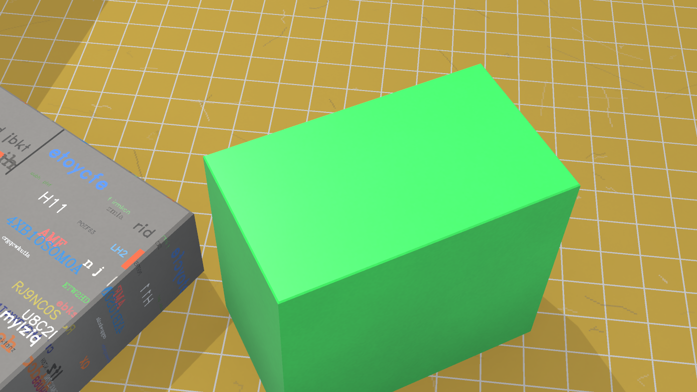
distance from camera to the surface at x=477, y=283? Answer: 0.209 meters
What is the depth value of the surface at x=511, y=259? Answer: 0.208 meters
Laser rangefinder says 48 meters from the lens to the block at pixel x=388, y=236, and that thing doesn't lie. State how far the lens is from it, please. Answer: That 48 meters doesn't fit this picture. I'd estimate 0.187 meters.
